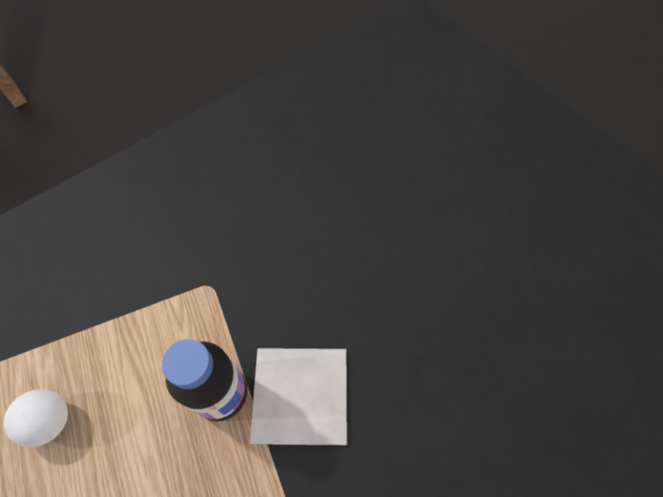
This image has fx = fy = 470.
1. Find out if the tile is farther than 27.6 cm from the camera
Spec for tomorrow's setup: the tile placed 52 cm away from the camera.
yep
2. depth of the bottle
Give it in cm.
about 30.8 cm
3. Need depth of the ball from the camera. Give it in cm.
about 35.4 cm
